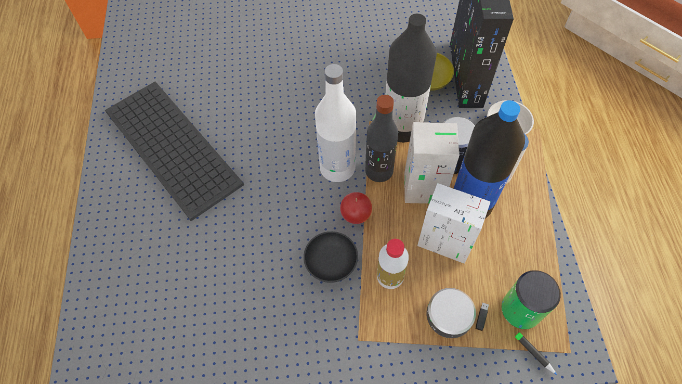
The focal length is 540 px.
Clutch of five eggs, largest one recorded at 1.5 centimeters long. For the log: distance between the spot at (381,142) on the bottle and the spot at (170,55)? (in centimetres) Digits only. 62.5
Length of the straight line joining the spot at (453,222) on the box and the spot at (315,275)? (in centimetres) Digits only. 27.7
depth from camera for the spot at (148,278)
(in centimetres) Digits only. 104.5
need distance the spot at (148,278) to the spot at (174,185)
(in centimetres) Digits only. 19.8
